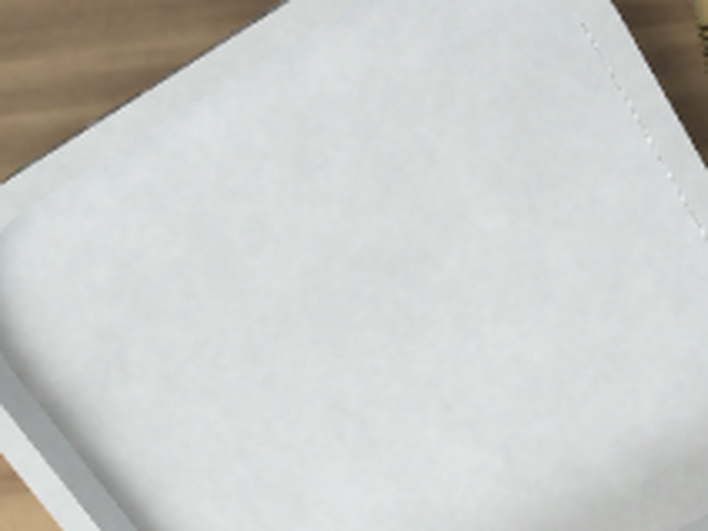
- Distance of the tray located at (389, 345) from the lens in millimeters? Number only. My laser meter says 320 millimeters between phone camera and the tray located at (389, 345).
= 320
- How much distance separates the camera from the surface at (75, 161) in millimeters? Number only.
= 295
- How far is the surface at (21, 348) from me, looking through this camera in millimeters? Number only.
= 324
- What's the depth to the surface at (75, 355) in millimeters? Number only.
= 324
